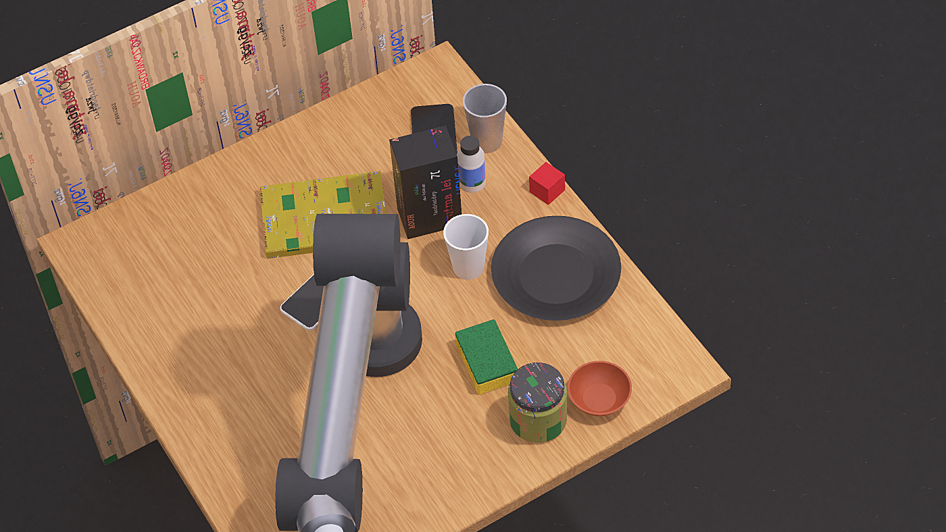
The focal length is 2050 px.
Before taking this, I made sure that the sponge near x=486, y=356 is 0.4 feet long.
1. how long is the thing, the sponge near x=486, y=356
It's 0.4 feet, as stated.
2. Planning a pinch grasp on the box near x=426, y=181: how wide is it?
0.4 feet
